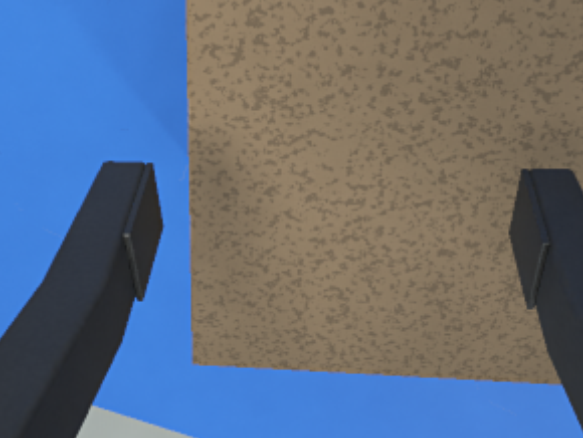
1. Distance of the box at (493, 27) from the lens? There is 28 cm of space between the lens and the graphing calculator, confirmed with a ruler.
16.2 cm.
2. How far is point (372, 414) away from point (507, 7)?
29.6 cm.
